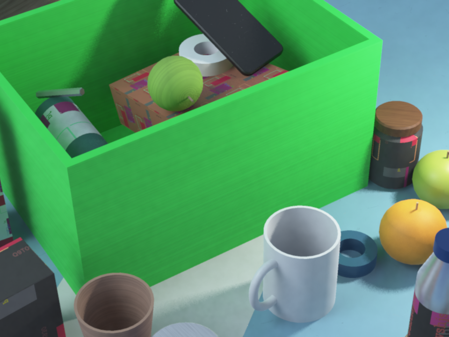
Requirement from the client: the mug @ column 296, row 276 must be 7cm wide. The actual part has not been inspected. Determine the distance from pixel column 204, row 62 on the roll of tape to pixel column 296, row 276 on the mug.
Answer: Around 31cm, point to point.
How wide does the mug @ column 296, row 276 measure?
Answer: Just about 8.2cm.
